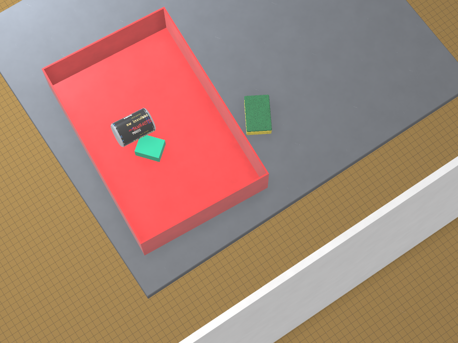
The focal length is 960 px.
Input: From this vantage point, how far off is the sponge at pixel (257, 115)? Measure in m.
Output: 2.79 metres
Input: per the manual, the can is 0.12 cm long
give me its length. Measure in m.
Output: It looks closer to 0.12 metres, so I'd double-check that 0.12 cm.
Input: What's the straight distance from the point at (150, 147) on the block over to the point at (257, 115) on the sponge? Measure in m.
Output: 0.33 metres
